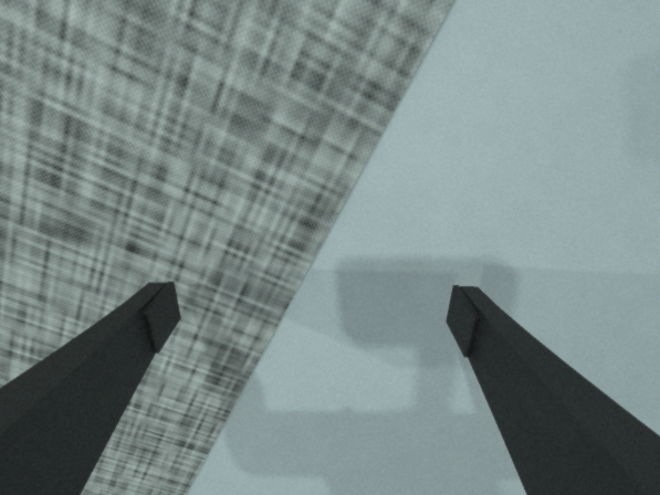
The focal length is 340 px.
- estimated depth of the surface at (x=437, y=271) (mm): 140
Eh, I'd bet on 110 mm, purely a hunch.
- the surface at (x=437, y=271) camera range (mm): 140
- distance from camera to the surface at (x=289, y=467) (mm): 197
